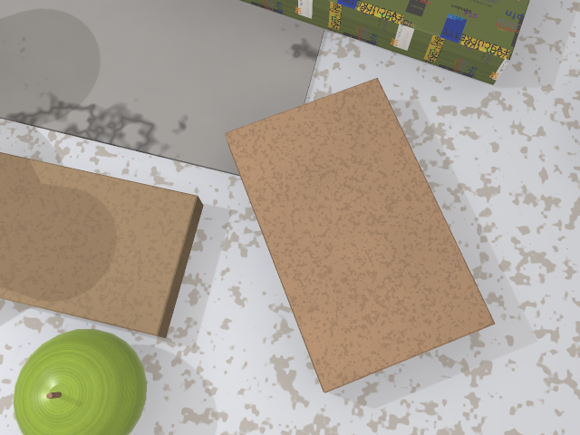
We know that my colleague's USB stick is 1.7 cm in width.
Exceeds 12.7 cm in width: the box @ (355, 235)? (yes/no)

No

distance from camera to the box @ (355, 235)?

29.8 cm

